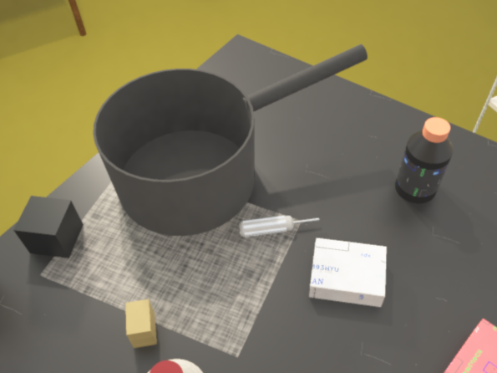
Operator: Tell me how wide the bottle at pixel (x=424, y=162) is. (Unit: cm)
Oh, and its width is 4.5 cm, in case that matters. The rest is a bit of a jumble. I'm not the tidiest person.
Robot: 4.5
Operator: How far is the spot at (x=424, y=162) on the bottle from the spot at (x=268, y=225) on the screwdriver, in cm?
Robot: 17
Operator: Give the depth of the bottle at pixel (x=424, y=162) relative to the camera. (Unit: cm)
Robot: 52.2
